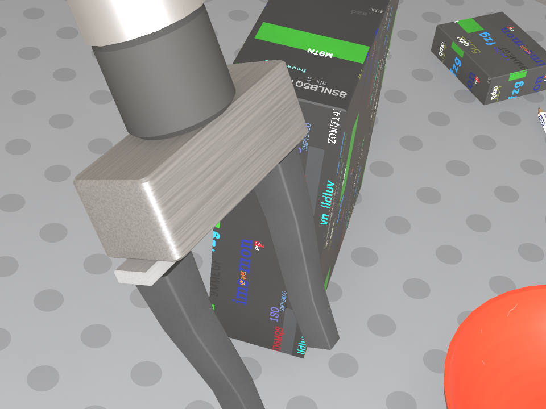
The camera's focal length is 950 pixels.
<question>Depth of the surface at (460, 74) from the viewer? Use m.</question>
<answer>0.797 m</answer>
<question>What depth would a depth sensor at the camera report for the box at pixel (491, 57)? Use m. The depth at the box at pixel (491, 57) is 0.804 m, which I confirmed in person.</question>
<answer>0.804 m</answer>
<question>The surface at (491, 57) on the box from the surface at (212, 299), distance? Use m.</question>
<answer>0.364 m</answer>
